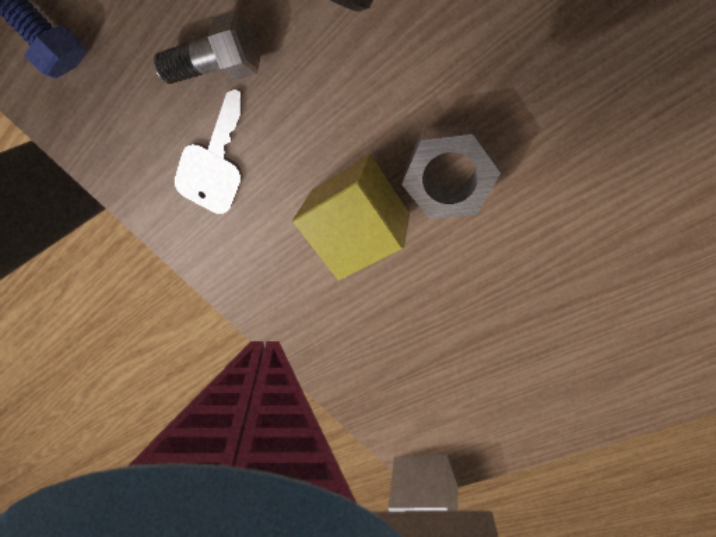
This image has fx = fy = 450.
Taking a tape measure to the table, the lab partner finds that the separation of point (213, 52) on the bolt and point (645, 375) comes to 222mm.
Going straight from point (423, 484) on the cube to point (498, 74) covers 207mm.
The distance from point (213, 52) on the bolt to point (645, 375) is 222mm.
